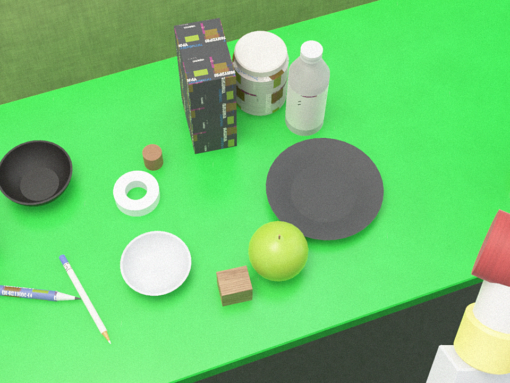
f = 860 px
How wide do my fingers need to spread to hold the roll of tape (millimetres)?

64 millimeters

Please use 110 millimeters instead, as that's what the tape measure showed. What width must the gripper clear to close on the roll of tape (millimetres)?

110 millimeters

